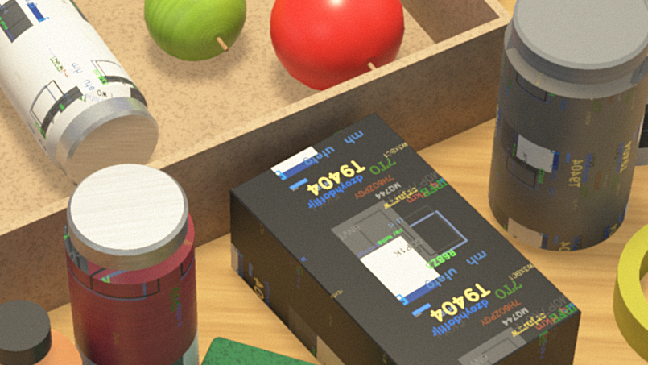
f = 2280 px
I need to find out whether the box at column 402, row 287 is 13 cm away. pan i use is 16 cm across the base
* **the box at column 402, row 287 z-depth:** 114 cm.
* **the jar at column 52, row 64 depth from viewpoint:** 124 cm.
